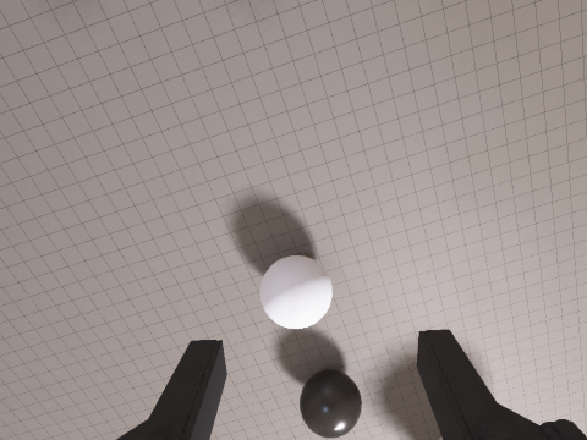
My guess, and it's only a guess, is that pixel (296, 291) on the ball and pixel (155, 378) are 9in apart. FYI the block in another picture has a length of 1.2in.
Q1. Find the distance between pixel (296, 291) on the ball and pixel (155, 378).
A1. about 5.4in

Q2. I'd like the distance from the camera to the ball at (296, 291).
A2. about 7.8in

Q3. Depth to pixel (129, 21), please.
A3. about 7.3in

